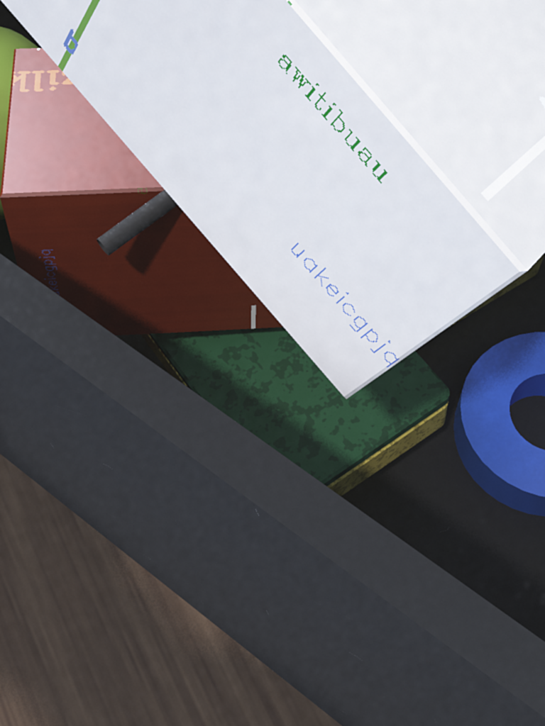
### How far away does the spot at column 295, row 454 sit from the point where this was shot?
34 centimetres

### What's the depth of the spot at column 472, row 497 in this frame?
38.6 centimetres

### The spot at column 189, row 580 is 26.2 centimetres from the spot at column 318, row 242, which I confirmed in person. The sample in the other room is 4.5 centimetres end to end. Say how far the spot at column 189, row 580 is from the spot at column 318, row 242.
26.2 centimetres

